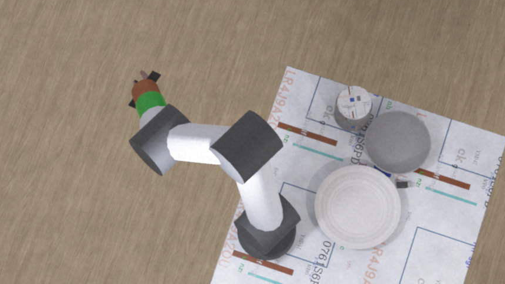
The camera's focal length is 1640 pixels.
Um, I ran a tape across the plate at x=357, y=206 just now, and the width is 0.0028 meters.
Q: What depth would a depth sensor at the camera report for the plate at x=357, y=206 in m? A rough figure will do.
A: 3.8 meters
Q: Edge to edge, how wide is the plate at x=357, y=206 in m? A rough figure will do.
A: About 0.2 meters, going by the photo. Is 0.0028 meters a typo?
